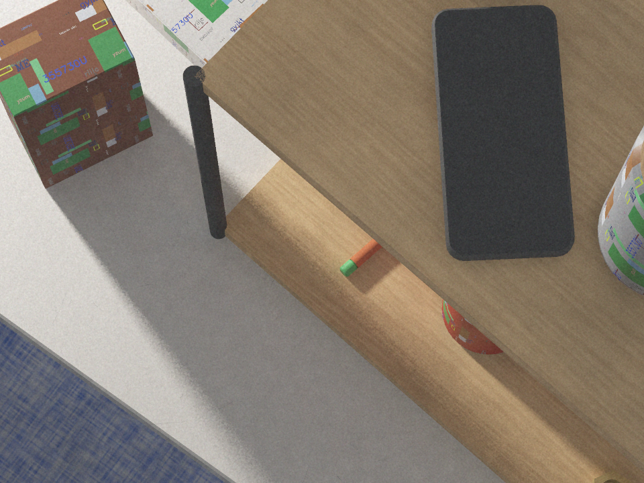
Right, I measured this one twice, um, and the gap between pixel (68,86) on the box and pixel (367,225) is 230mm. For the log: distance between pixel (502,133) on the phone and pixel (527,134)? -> 11mm
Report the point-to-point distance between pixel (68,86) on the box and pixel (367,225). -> 230mm
